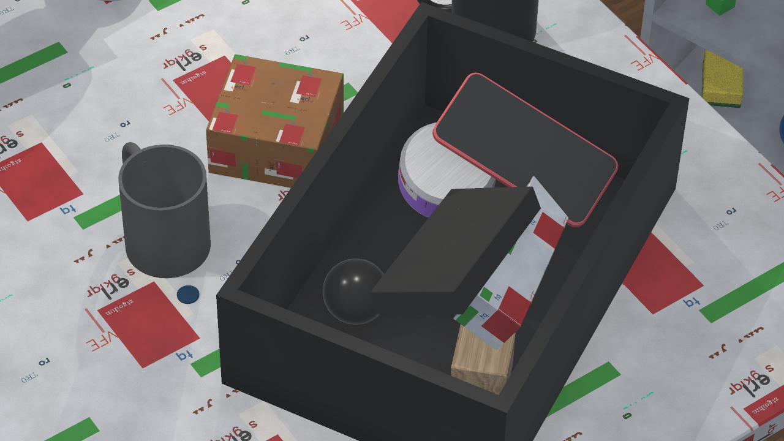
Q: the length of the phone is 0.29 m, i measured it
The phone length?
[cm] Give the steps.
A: Actual span: about 29.0 cm (from the question)
Answer: 29.0 cm
